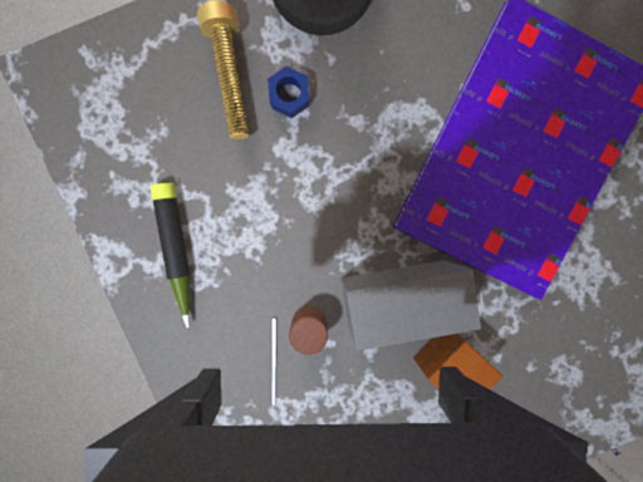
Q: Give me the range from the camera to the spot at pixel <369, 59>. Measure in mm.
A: 281mm
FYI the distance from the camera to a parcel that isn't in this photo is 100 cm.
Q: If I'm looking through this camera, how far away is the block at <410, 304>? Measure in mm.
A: 244mm
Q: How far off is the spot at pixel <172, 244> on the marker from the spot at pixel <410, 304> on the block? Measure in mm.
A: 195mm
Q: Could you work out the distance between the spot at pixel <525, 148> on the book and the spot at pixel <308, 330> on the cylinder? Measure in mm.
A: 238mm
